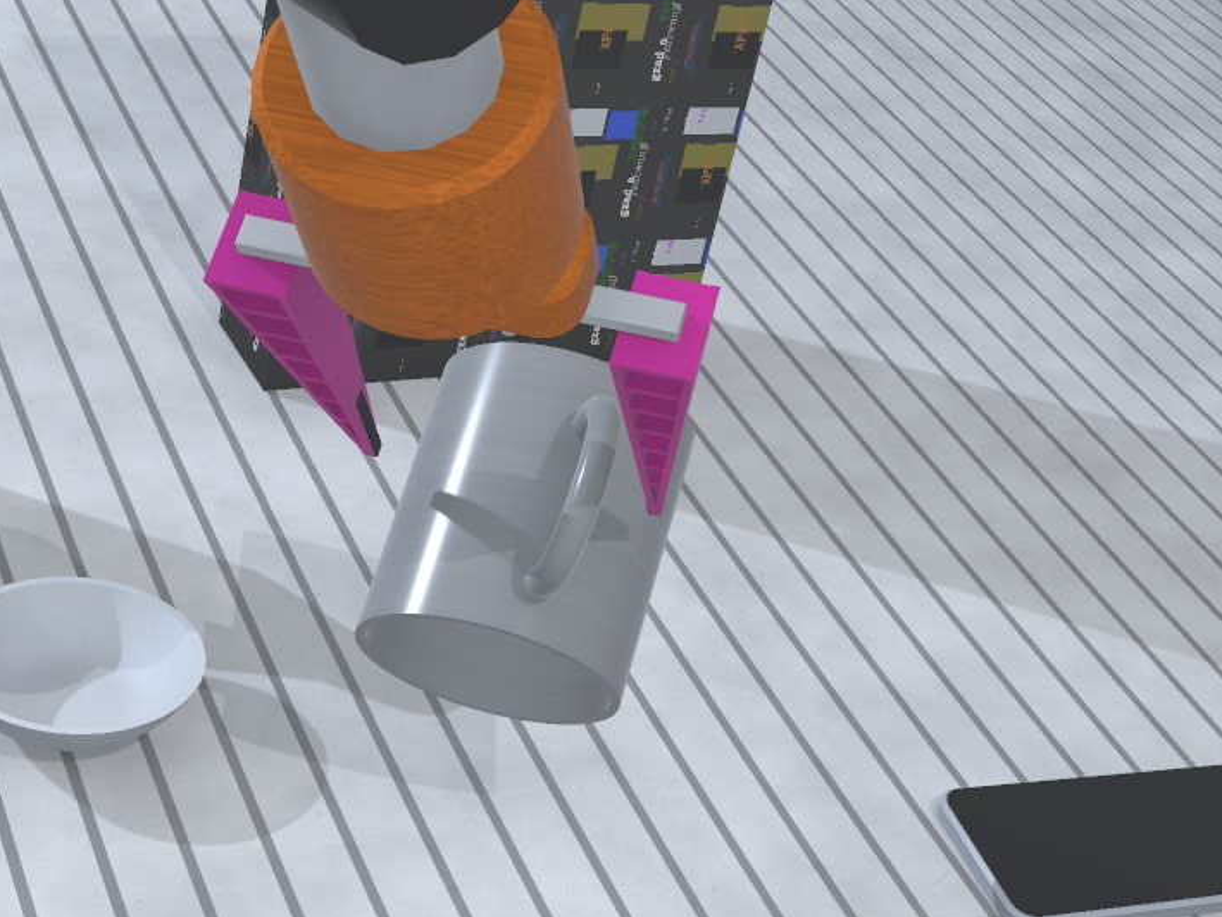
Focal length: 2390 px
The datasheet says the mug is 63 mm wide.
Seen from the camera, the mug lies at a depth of 551 mm.
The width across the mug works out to 63 mm.
